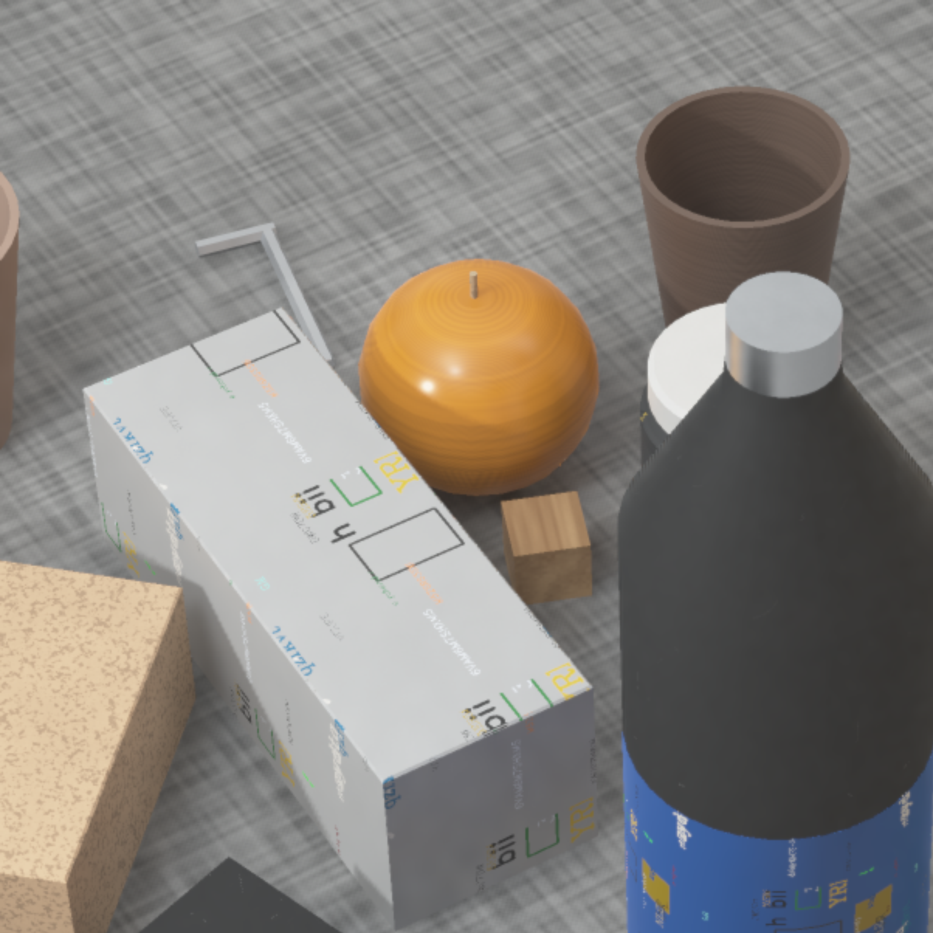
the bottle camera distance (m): 1.24
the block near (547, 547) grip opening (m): 0.03
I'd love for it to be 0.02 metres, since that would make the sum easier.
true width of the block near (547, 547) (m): 0.03
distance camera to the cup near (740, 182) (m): 1.61
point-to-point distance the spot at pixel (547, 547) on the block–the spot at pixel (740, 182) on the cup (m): 0.16
